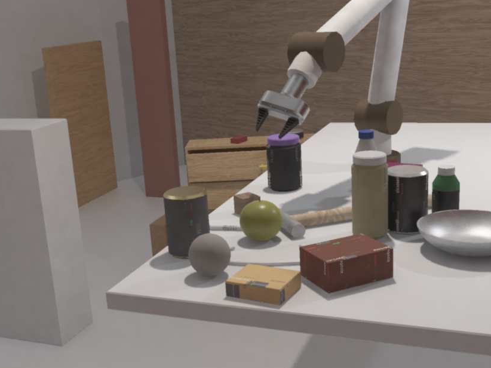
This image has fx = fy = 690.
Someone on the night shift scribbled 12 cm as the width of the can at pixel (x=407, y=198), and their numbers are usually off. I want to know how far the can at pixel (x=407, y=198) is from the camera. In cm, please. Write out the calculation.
True span ≈ 6.8 cm
Edges: (387, 199), (427, 199)
Span in pixels = 427 - 387 = 40 px
Depth = focal length × true span / span in pixels = 690 × 6.8 / 40 = 117.3 cm
